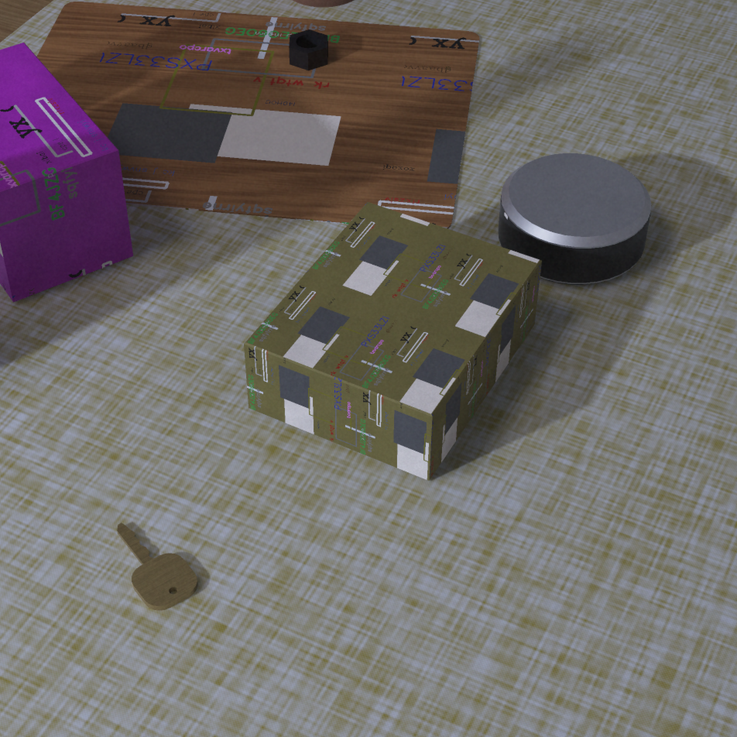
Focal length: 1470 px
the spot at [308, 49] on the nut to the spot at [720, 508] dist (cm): 43.7
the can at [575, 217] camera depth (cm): 82.1
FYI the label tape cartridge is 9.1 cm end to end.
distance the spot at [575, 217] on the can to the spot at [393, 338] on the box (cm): 15.3
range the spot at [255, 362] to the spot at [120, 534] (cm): 10.8
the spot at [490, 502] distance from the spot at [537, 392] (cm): 8.1
